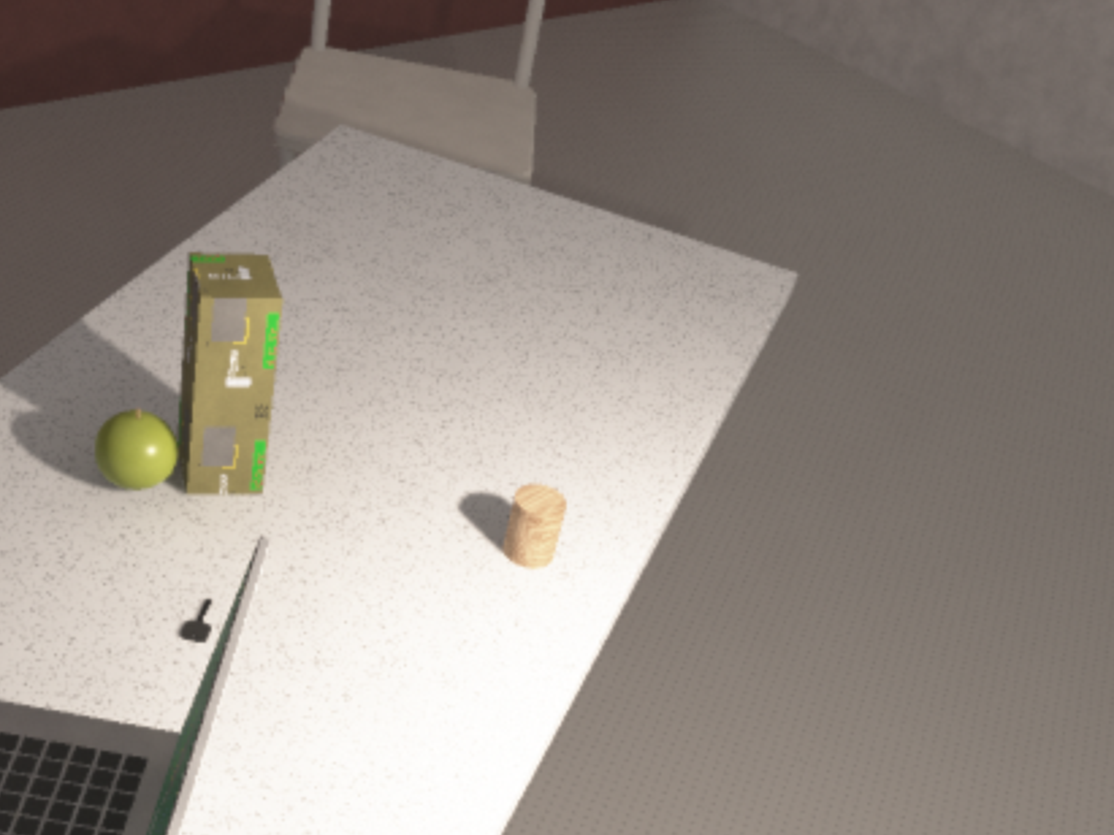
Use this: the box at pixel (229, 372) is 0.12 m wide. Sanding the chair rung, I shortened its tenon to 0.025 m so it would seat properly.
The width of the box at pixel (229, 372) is 0.12 m.
